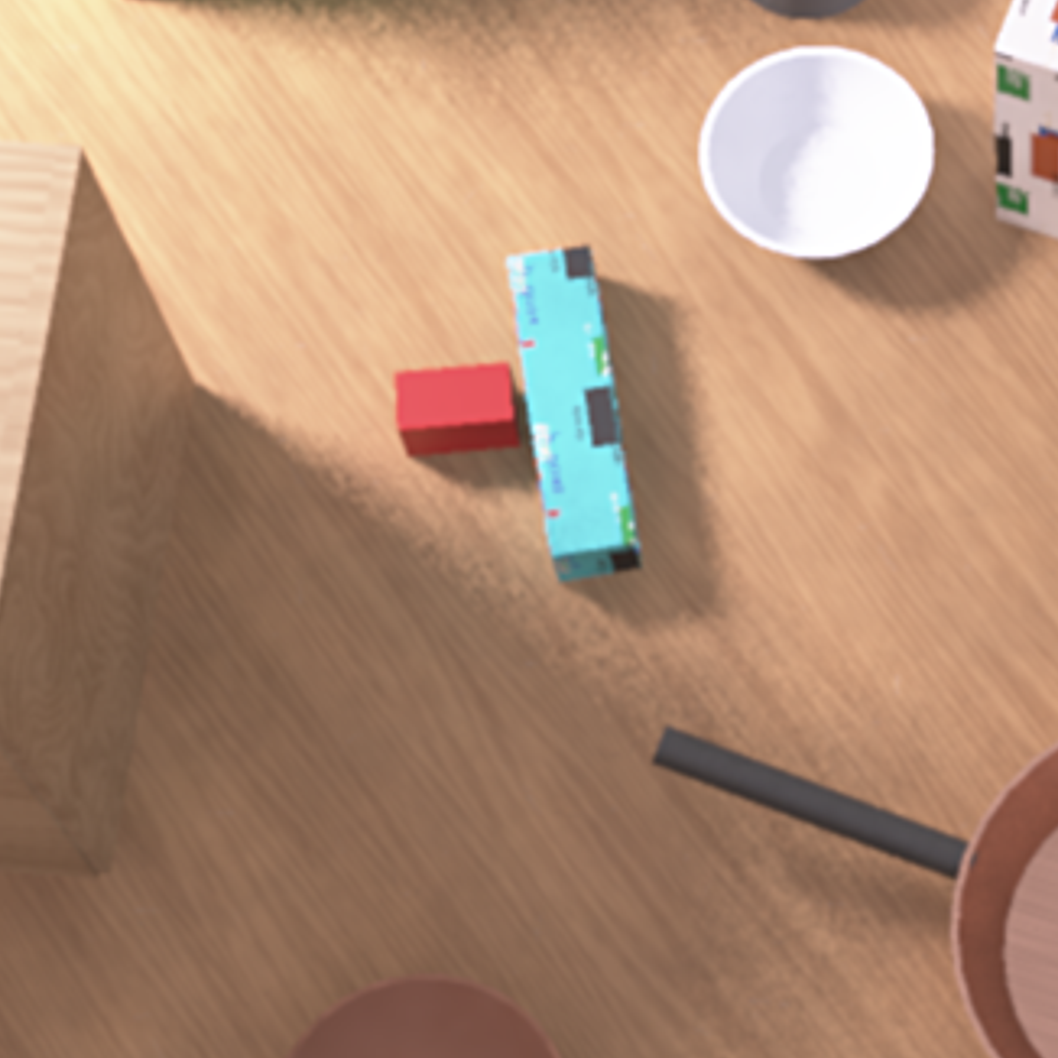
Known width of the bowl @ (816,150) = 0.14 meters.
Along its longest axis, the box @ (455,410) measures 0.07 meters.
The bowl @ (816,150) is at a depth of 2.46 meters.
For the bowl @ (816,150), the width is 0.14 meters.
